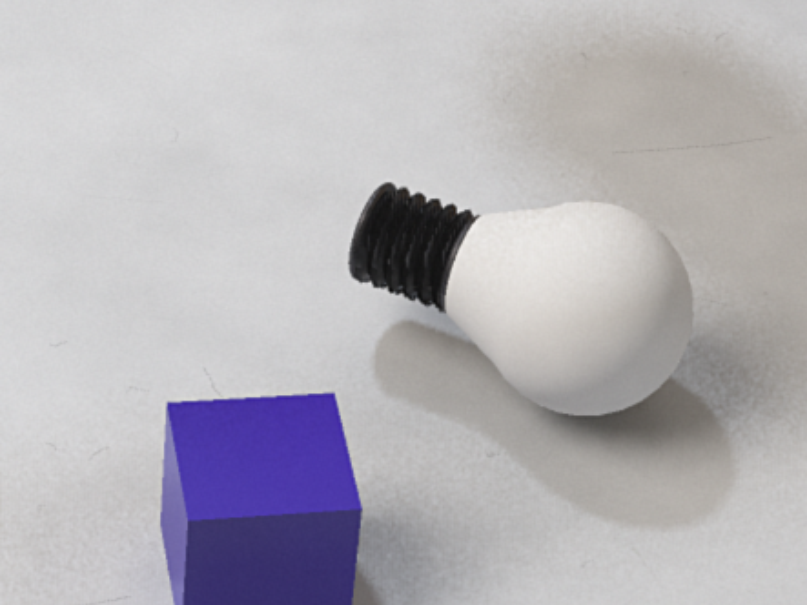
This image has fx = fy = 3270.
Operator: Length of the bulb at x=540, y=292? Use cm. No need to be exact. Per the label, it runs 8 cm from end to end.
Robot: 8 cm, as you mentioned.
